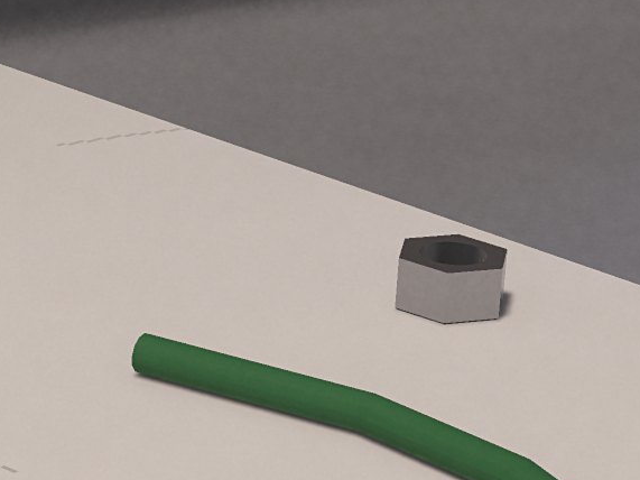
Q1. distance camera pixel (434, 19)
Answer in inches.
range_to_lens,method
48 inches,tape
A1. 48 inches

